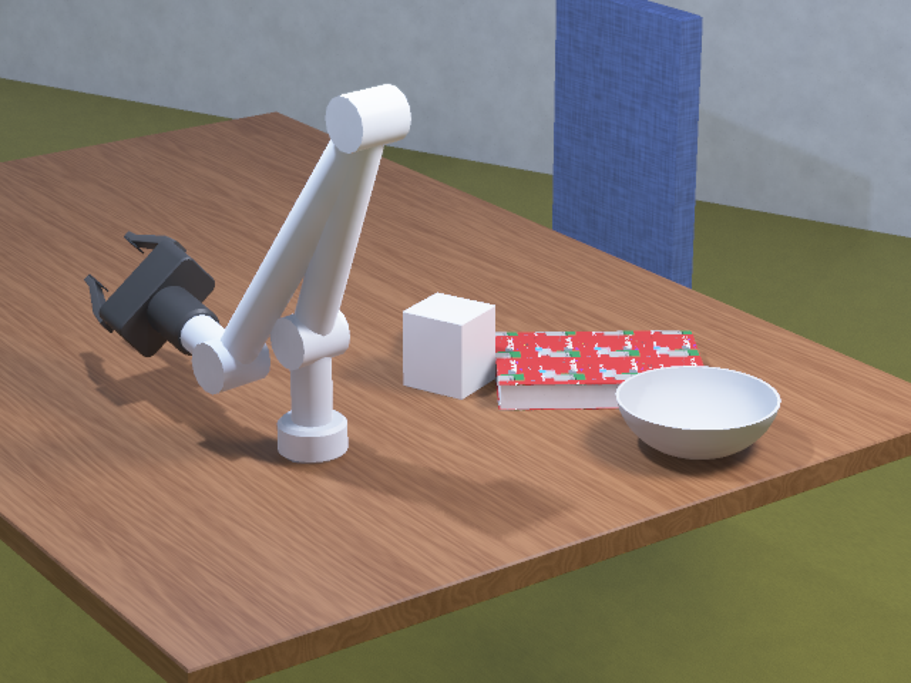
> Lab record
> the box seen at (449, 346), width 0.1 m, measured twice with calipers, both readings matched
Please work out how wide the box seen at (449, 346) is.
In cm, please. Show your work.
True size ≈ 10.0 cm (from the question)
No estimate is needed, so the answer is 10.0 cm.
